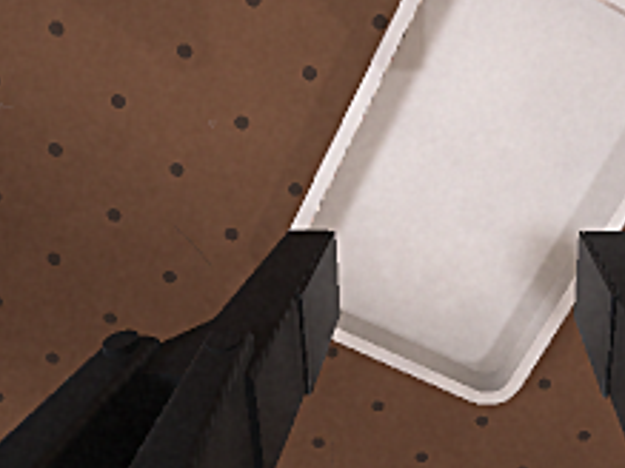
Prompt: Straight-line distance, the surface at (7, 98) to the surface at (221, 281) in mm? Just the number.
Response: 101

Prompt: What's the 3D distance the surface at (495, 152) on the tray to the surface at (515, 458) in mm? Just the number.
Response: 138

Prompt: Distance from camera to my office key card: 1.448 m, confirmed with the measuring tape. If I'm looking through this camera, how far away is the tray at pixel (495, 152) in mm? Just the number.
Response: 188

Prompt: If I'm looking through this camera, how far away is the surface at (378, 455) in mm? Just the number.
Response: 254

